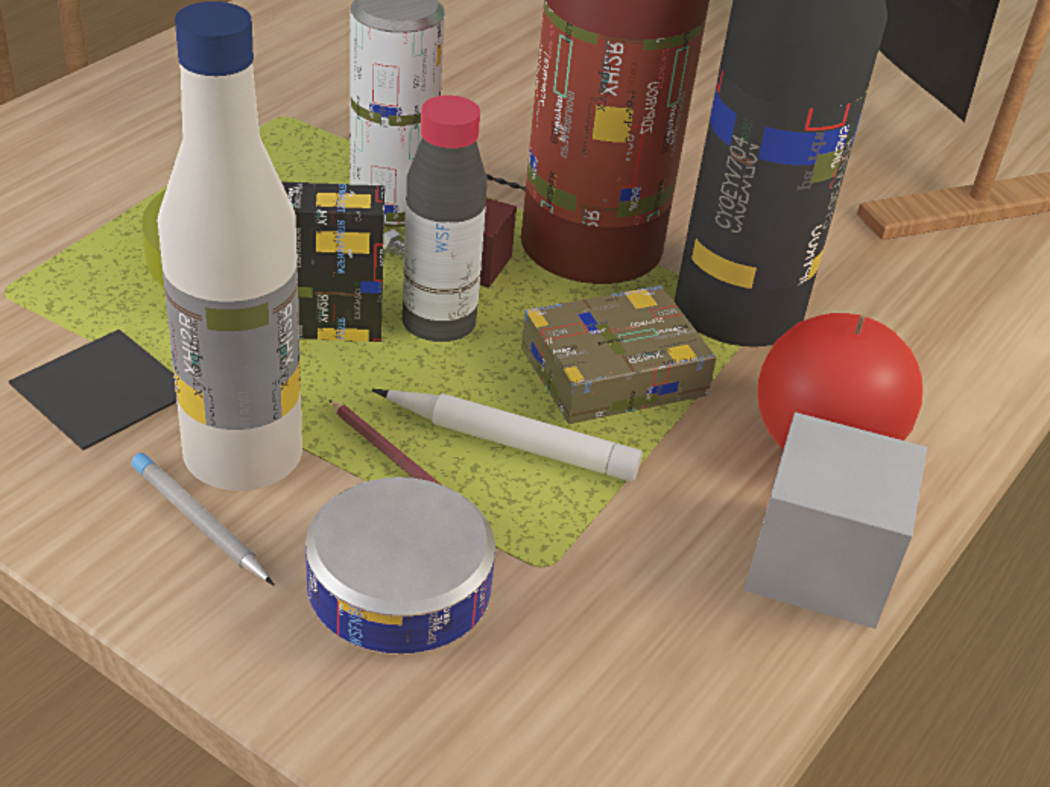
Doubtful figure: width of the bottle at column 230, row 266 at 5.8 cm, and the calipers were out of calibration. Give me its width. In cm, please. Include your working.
Depth ≈ 61.8 cm
Endpoints: (162, 248), (296, 243)
Span in pixels = √((296 − 162)² + (248 − 243)²) = 134 px
Focal length ≈ 1420 px
Actual span = depth × span in pixels / focal length = 61.8 × 134 / 1420 = 5.8 cm
